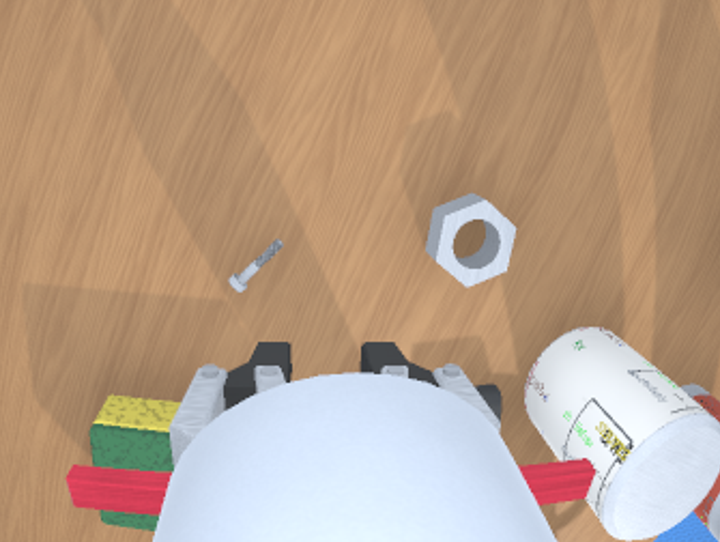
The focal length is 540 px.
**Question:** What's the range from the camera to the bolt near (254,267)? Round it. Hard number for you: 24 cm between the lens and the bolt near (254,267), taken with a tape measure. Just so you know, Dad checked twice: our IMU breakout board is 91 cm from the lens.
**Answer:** 24 cm from the camera.

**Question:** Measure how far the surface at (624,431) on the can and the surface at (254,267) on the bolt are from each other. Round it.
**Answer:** Straight line: 18 cm.

